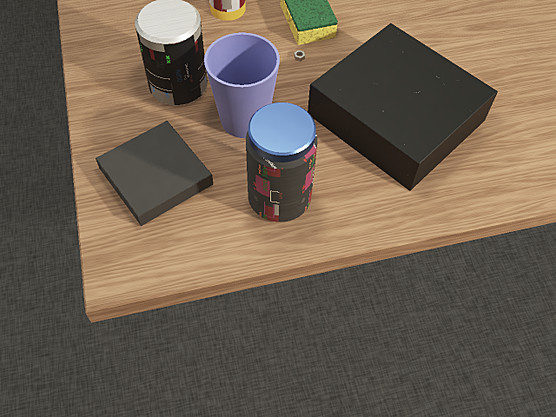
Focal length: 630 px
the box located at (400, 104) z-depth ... 72.2 centimetres.
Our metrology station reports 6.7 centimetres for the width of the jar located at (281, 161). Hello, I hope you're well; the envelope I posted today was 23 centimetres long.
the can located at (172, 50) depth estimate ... 70.1 centimetres.
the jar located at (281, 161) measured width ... 6.7 centimetres.
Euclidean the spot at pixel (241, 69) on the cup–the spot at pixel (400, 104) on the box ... 18.9 centimetres.
